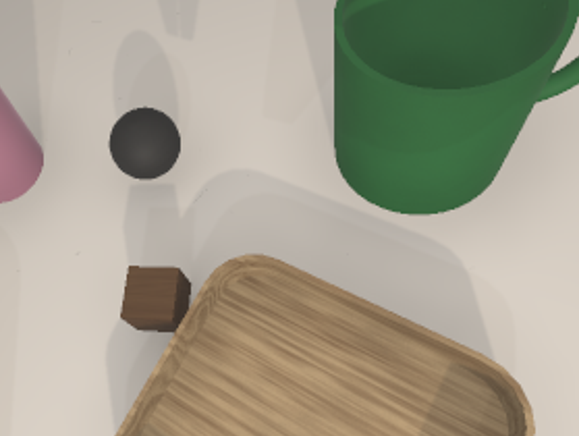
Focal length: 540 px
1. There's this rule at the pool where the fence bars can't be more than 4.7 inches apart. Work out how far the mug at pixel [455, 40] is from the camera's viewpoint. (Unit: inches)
10.9
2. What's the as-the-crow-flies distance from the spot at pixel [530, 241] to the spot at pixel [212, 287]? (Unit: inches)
5.7
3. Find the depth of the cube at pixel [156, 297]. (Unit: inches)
9.6
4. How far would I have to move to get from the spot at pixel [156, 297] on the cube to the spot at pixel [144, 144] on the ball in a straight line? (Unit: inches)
3.2
